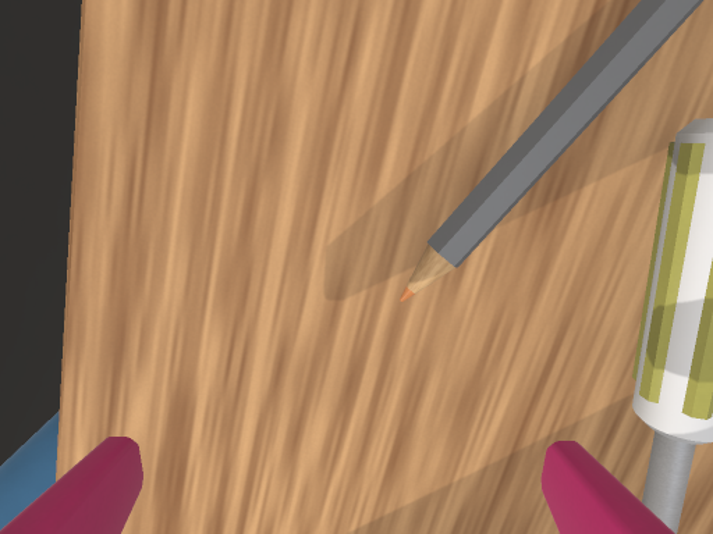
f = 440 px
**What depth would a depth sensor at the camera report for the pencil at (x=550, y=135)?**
Depth: 9.8 centimeters.

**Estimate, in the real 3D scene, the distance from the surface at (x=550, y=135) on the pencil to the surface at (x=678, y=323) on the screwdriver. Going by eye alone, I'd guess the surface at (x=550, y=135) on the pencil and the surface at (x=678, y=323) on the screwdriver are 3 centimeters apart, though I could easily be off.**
Around 5.4 centimeters.

